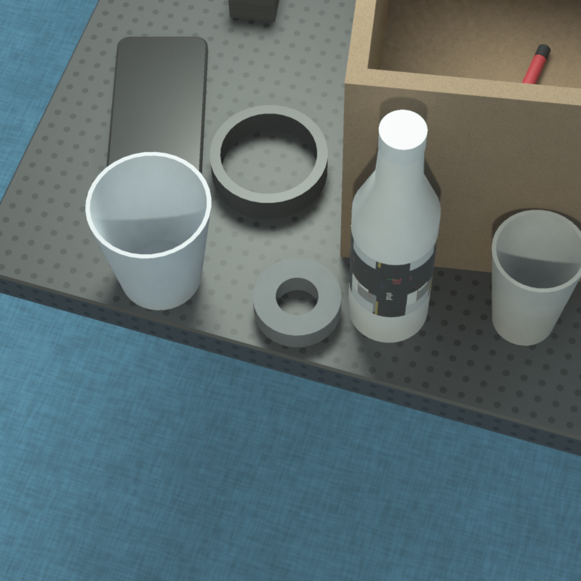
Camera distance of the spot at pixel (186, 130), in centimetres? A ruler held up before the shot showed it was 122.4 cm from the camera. 122.4 cm
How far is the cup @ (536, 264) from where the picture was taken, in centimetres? Approx. 112.1 cm
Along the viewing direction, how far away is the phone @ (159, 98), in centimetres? Approx. 124 cm
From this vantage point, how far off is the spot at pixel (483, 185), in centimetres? Approx. 106.3 cm
